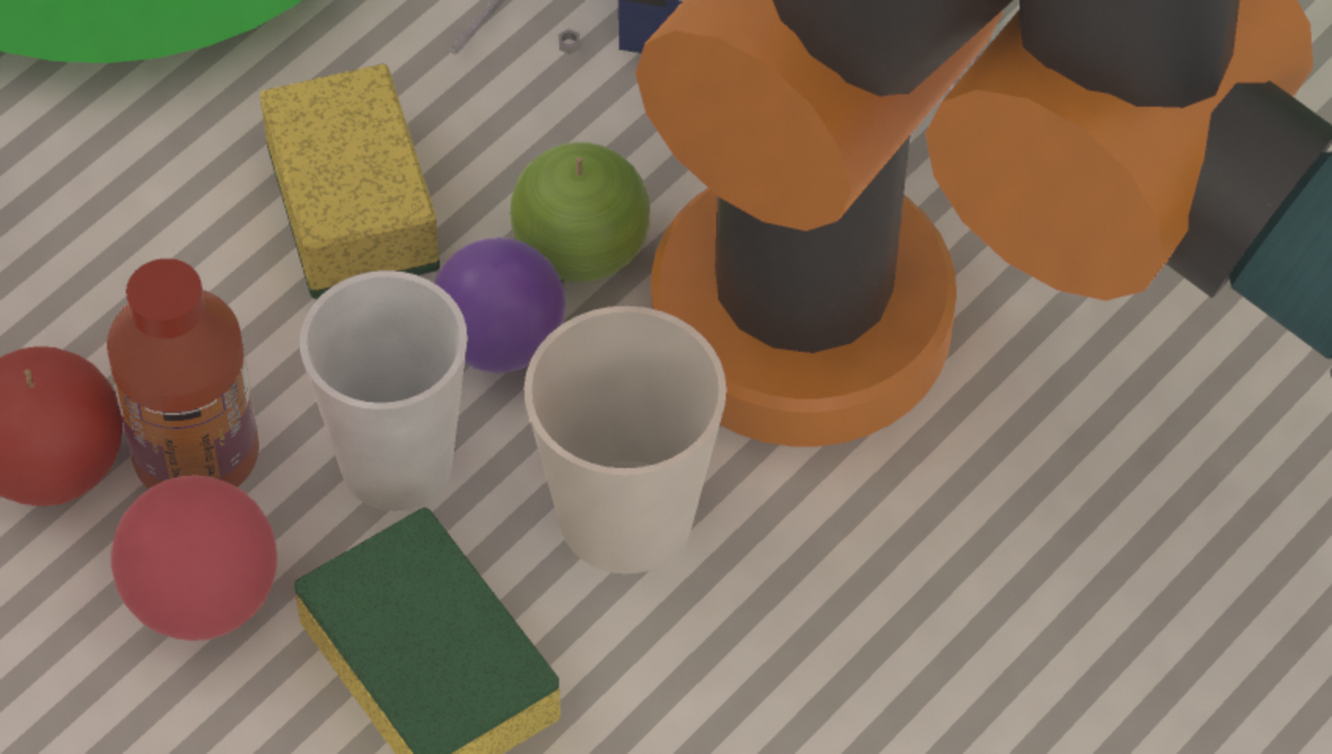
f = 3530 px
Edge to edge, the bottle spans 0.05 meters.
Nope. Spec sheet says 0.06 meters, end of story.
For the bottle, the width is 0.06 meters.
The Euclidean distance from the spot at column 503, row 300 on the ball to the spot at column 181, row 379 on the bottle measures 0.16 meters.
